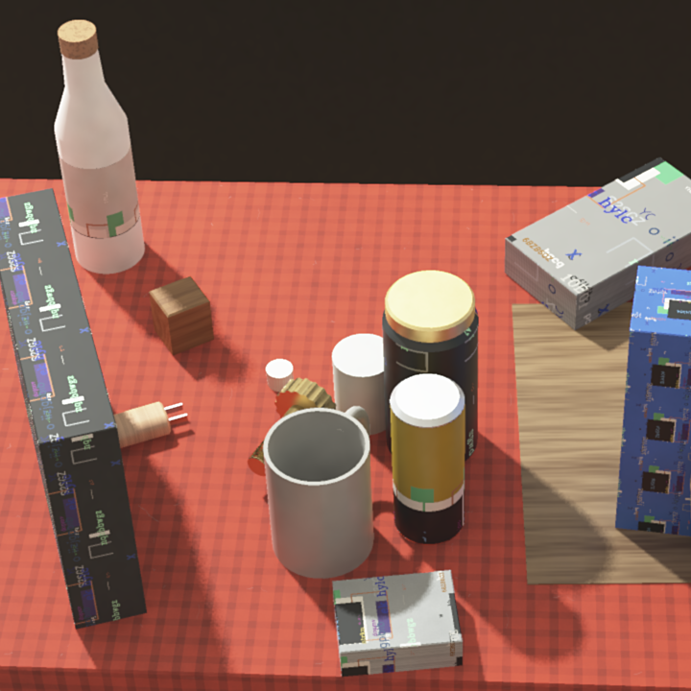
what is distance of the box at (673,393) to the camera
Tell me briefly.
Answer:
The distance between the lens and the box at (673,393) is 1.47 m.
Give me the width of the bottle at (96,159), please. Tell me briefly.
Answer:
Edge to edge, the bottle at (96,159) spans 0.06 m.
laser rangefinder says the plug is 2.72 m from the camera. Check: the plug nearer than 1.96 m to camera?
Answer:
no
